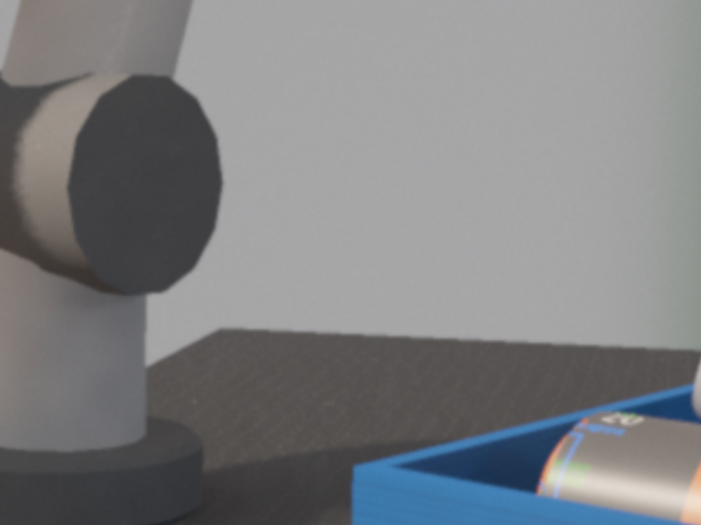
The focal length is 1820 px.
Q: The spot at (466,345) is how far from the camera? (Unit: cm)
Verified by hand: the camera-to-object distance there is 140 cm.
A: 140 cm
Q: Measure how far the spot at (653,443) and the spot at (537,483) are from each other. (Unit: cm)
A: 7.5 cm
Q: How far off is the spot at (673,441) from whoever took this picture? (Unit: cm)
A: 60.7 cm
